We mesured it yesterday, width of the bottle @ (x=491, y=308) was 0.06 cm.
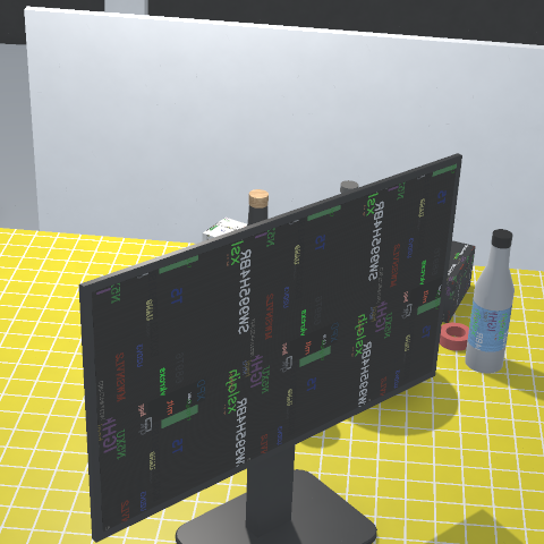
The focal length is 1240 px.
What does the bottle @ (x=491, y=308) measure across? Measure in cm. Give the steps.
0.06 cm can't be right, so I'll go by the picture.
Depth ≈ 187.0 cm
Edge pixels: (474, 298), (511, 303)
Size in the image = √((511 - 474)² + (303 - 298)²) = 37 px
Actual size = depth · size in the image / focal length = 187.0 · 37 / 1240 = 5.6 cm
